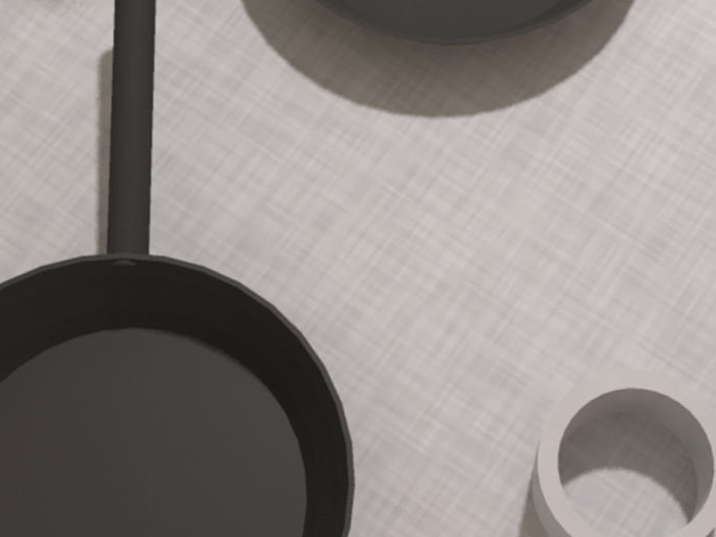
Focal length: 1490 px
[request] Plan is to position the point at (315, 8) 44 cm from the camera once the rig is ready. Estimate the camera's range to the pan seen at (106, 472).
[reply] 77 cm
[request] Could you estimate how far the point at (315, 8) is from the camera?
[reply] 86 cm
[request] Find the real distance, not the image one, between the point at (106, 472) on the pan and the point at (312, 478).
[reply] 11 cm
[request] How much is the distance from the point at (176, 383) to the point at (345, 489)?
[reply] 12 cm
